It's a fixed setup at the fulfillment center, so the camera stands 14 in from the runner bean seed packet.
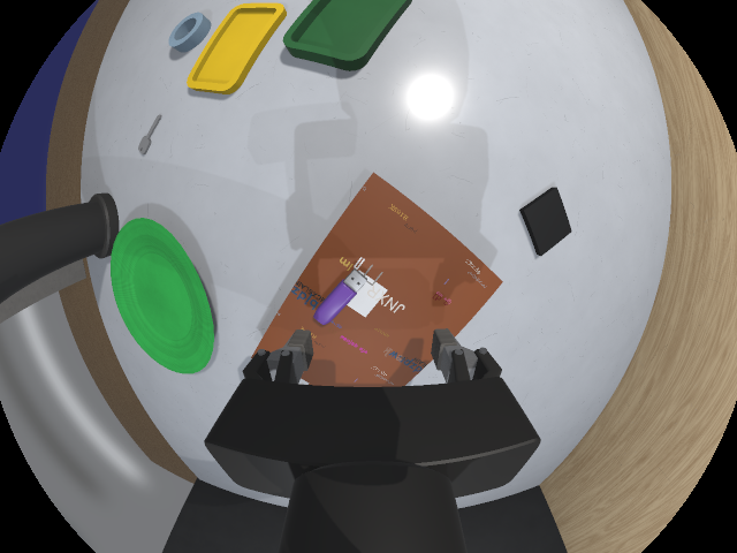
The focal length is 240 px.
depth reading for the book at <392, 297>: 7 in
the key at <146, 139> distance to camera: 6 in
